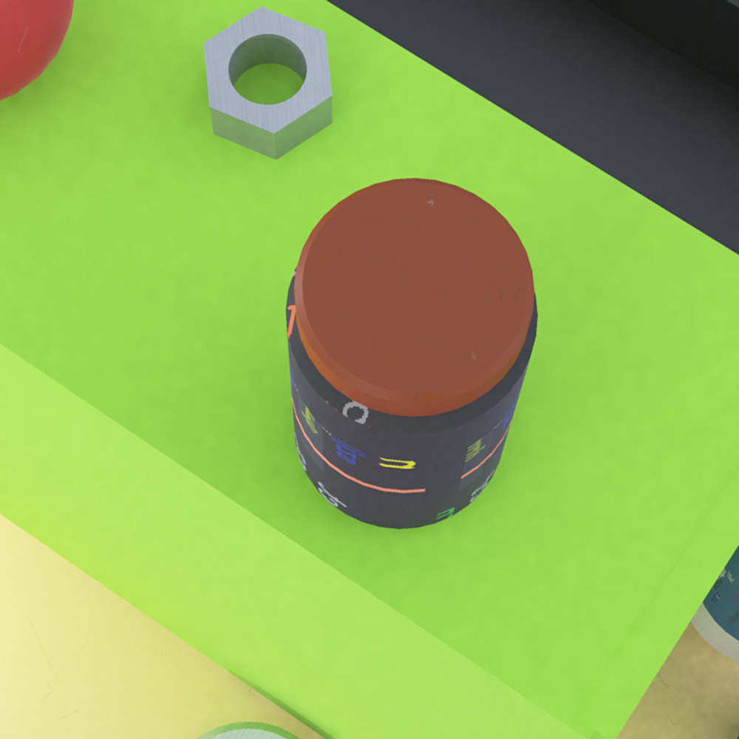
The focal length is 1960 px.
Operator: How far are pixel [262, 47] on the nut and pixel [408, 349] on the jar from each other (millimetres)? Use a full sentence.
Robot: Taking depth into account, pixel [262, 47] on the nut and pixel [408, 349] on the jar are 188 mm apart.
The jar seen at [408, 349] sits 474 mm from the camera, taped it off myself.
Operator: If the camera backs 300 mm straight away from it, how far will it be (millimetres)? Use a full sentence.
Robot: It works out to 774 mm.
